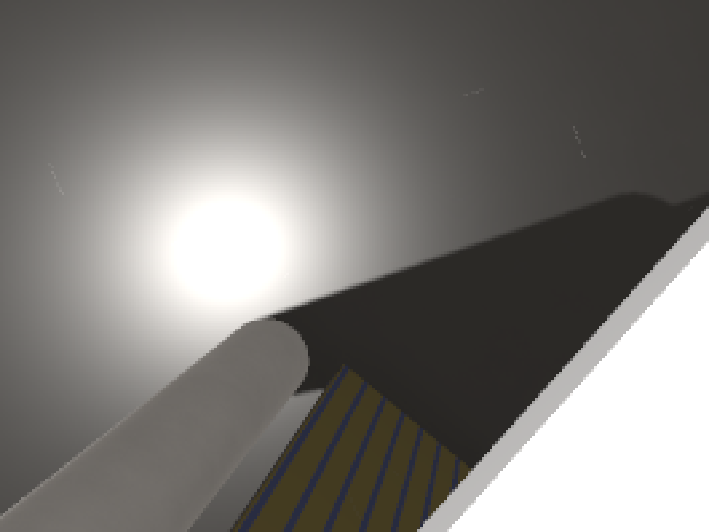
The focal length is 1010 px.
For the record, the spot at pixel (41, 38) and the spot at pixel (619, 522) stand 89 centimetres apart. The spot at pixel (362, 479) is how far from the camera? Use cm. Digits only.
79

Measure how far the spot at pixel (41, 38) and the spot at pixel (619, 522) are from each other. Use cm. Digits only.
89

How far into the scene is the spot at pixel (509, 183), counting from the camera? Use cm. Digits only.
94

